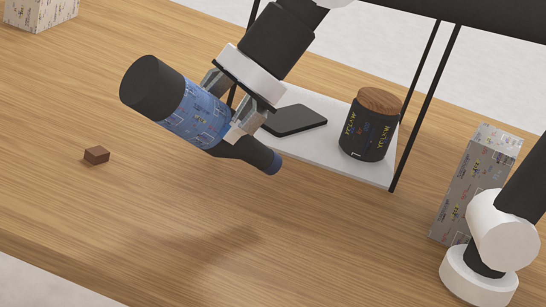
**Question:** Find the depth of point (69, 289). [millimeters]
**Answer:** 1765mm

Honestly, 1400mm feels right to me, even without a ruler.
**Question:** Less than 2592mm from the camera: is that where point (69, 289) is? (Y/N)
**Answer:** Y

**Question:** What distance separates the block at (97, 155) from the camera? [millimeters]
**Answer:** 956mm

